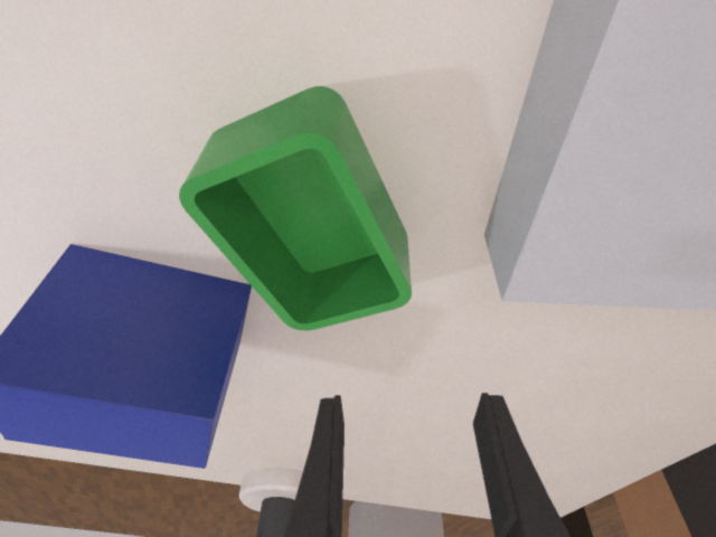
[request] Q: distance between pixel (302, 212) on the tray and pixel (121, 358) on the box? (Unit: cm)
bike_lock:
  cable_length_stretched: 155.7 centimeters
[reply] 10.8 cm
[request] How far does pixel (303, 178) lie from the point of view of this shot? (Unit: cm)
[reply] 19.8 cm
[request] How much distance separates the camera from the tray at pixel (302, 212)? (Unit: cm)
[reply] 21.1 cm
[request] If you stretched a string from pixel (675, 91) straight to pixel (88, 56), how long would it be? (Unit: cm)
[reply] 20 cm
